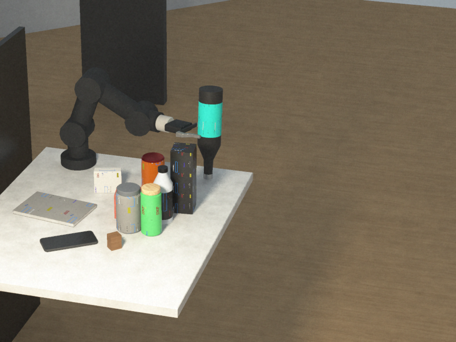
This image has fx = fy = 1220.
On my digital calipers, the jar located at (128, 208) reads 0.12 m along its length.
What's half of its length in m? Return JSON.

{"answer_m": 0.06}

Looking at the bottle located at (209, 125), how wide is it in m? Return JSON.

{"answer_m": 0.06}

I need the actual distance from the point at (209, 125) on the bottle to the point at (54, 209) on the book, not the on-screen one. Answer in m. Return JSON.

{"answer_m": 0.44}

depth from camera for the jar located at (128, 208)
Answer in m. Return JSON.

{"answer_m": 2.83}

